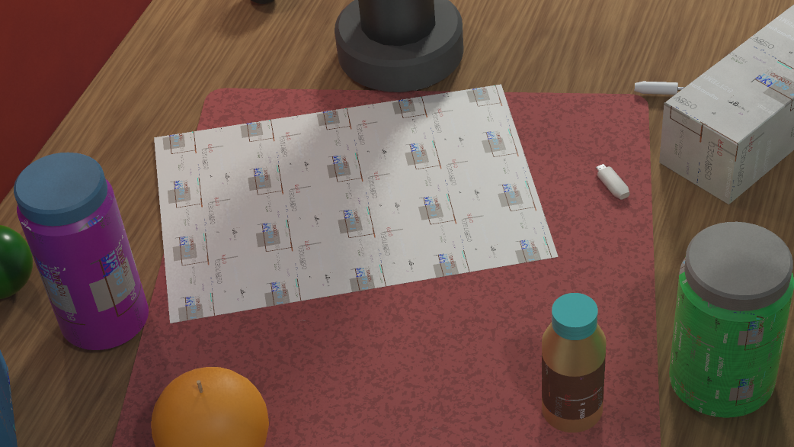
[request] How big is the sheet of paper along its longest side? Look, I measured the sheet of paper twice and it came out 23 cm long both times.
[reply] 23 cm.
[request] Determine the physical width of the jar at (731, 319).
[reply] Around 5.7 cm.
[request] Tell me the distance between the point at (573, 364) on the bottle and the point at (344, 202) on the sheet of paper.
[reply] Around 23.1 cm.
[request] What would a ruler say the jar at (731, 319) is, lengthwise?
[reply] Around 10.8 cm.
